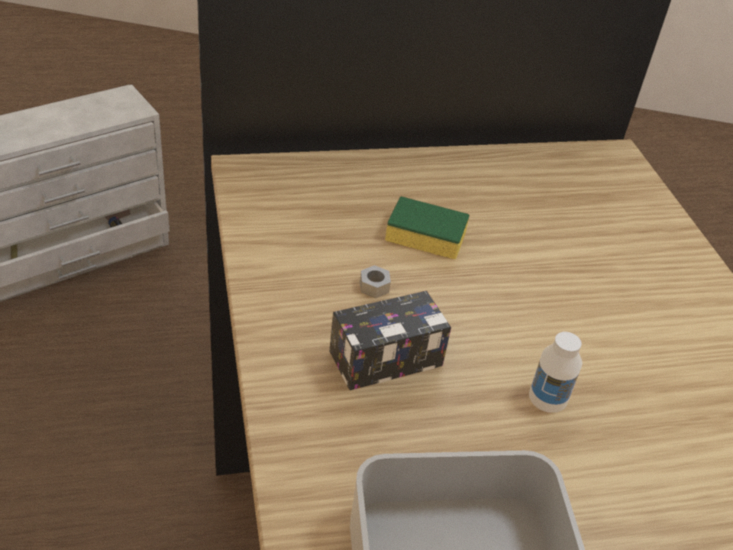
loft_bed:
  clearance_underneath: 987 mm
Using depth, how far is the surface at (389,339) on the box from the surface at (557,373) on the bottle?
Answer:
197 mm
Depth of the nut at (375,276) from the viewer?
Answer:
1180 mm
